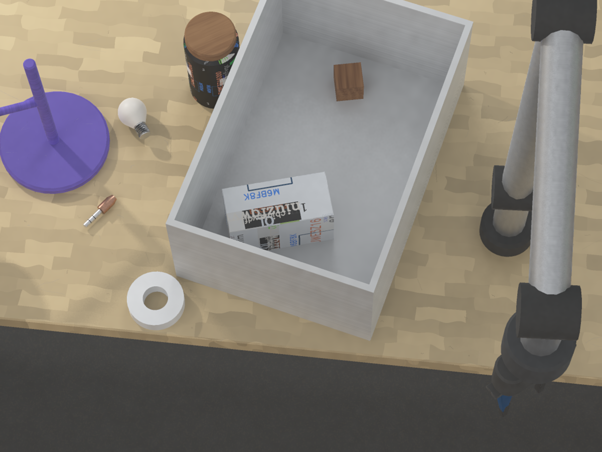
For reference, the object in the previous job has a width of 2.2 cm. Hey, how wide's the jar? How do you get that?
Distance from the camera ≈ 227.4 cm
Edges: (183, 47), (230, 67)
Apparent size = √((230 − 183)² + (67 − 47)²) = 51 px
Focal length ≈ 1800 px
True size = distance from the camera × apparent size / focal length = 227.4 × 51 / 1800 = 6.4 cm
